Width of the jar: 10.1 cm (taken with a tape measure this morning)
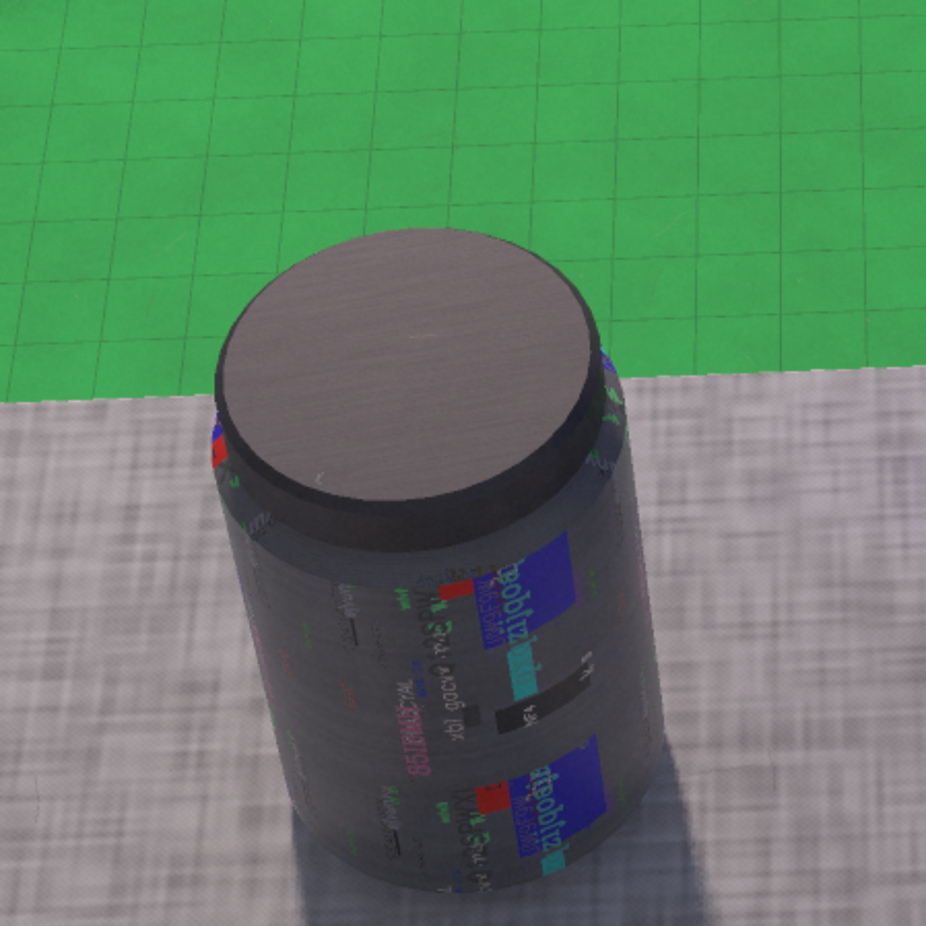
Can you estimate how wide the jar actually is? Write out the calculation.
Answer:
Real span ≈ 10.1 cm (as stated)
No estimate is needed, so the answer is 10.1 cm.
